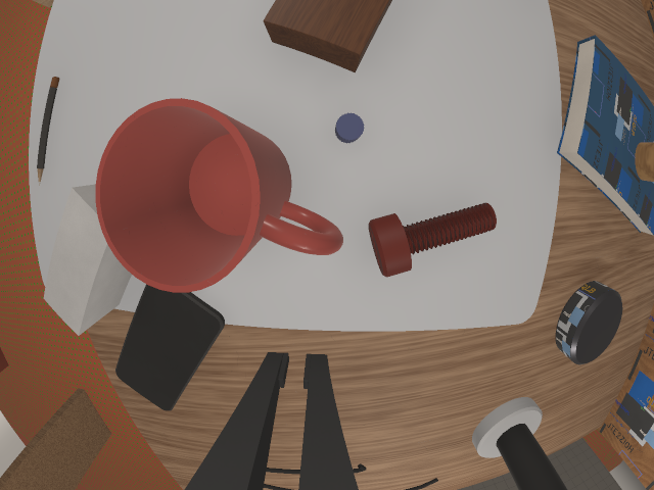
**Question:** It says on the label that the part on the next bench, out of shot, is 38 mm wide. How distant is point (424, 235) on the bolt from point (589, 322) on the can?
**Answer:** 198 mm

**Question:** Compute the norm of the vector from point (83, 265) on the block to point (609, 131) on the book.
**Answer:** 414 mm

